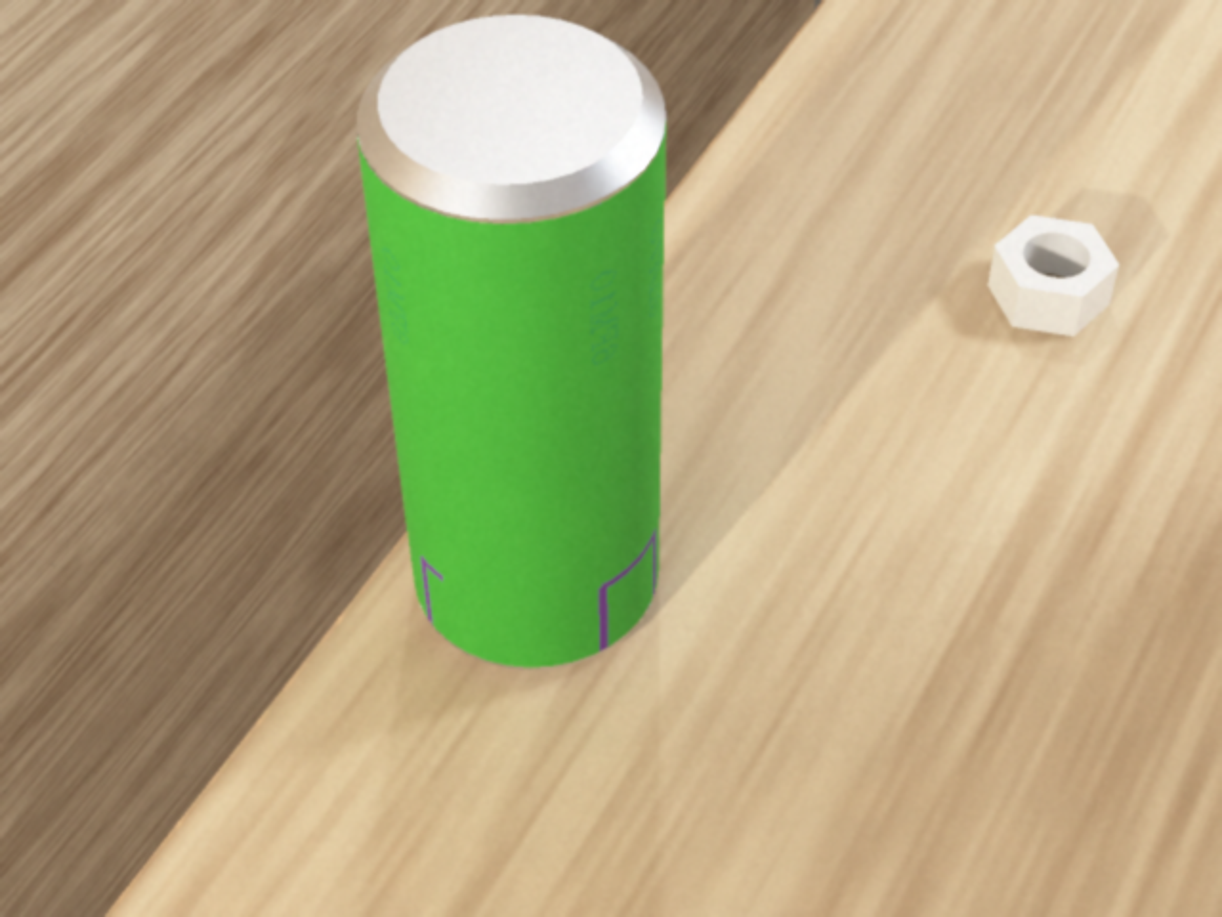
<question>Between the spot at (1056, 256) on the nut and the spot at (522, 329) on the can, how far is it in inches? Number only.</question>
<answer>7.9</answer>
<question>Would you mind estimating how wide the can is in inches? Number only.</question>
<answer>2</answer>
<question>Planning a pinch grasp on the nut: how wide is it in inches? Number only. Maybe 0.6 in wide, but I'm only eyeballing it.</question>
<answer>1.1</answer>
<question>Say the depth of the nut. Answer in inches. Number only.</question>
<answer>20.3</answer>
